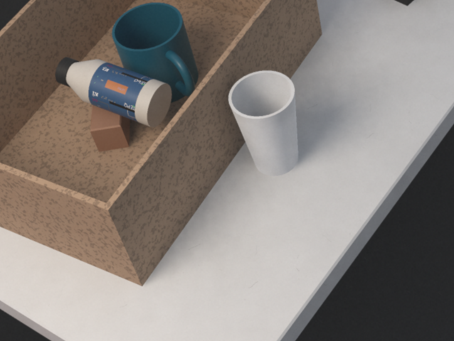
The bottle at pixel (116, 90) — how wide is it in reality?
4.8 cm
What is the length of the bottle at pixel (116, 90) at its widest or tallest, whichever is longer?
13 cm
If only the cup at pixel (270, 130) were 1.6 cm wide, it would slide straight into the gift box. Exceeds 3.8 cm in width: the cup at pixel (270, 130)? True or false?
true
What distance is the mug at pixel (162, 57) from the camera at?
107.1 cm
